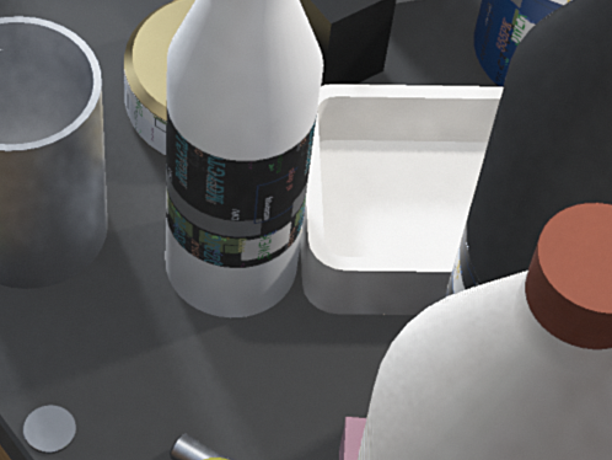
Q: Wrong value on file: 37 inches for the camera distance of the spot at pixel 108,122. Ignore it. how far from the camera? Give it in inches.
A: 30.4 inches
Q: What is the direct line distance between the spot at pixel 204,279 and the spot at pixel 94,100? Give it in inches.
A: 3.8 inches
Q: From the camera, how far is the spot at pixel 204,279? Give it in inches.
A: 27.3 inches
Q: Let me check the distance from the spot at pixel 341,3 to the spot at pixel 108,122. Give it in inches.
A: 4.9 inches
